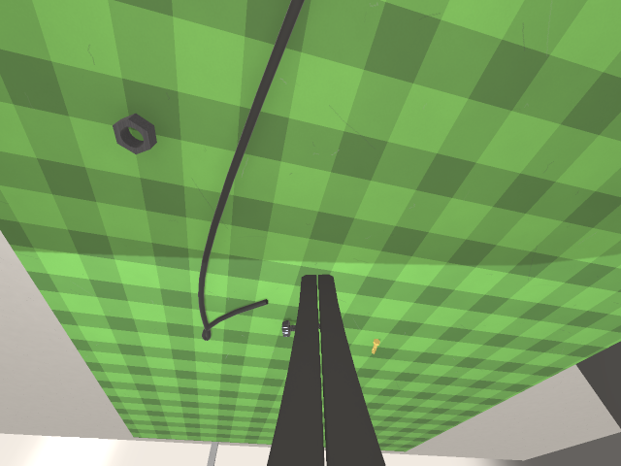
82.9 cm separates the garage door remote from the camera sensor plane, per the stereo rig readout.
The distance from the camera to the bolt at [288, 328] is 26 cm.
